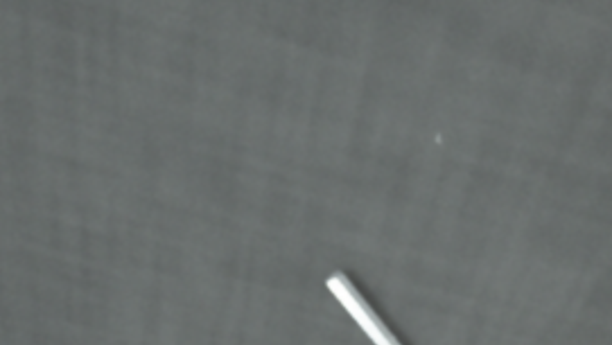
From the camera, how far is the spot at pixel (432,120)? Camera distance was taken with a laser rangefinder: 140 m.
I think there's been a mix-up: it looks like 138 mm, not 140 m.

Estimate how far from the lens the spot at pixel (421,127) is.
140 mm.

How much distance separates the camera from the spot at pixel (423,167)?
143 mm.

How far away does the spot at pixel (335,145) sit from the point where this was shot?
149 mm.

